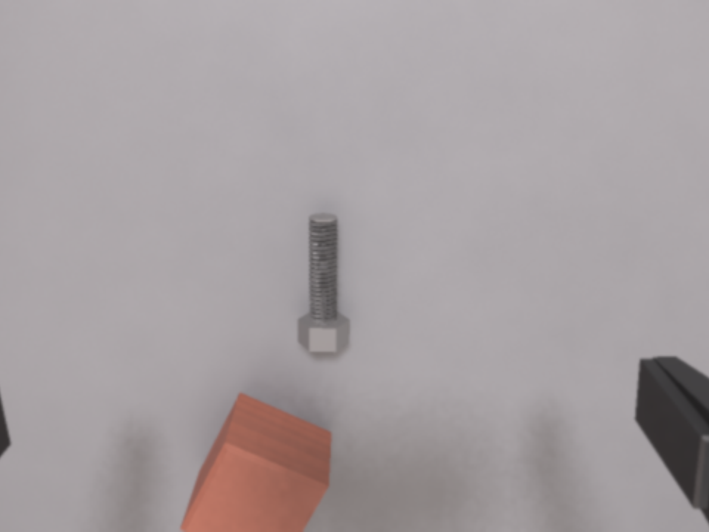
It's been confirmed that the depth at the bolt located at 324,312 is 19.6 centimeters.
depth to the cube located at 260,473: 18.9 centimeters
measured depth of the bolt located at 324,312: 19.6 centimeters
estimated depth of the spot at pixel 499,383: 21.3 centimeters
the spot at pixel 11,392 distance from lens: 21.3 centimeters
